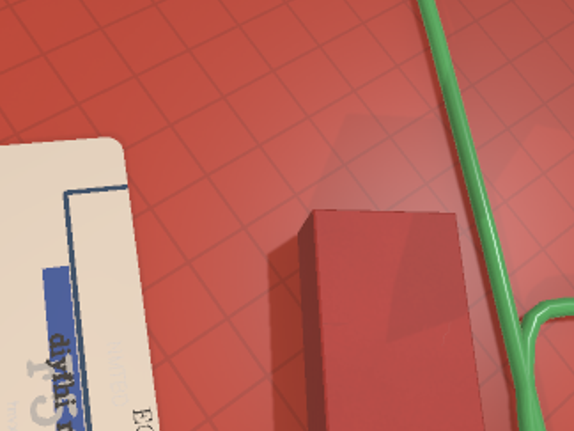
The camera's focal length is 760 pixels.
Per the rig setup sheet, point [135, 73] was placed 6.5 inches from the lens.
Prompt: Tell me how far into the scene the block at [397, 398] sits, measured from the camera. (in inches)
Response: 5.4 inches

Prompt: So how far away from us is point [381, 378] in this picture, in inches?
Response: 5.4 inches

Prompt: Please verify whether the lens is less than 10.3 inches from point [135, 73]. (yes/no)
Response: yes

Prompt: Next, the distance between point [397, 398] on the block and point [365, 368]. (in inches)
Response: 0.3 inches

